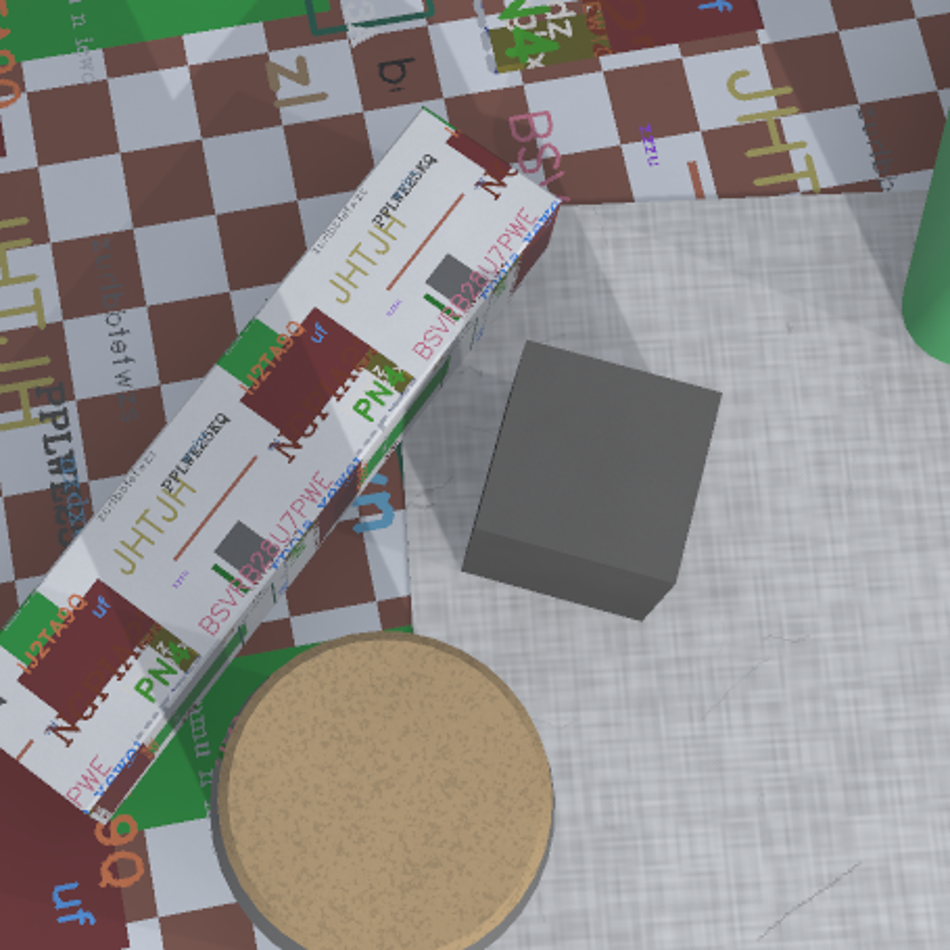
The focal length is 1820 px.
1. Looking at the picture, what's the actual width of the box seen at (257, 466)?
50 millimeters
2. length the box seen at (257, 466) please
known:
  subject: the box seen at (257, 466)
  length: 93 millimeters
93 millimeters
